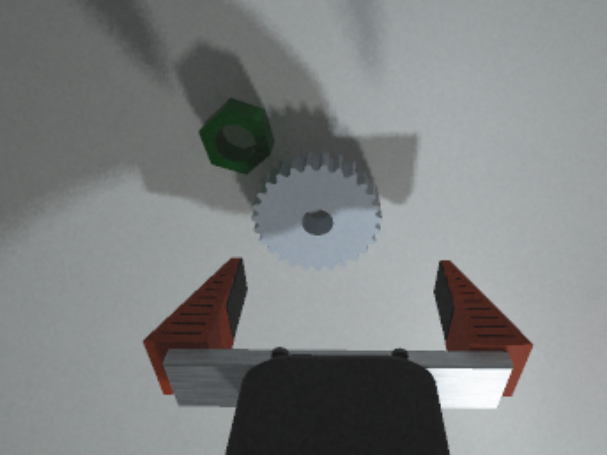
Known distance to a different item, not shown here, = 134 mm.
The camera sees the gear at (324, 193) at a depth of 182 mm.
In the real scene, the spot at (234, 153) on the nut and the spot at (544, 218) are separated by 155 mm, point to point.
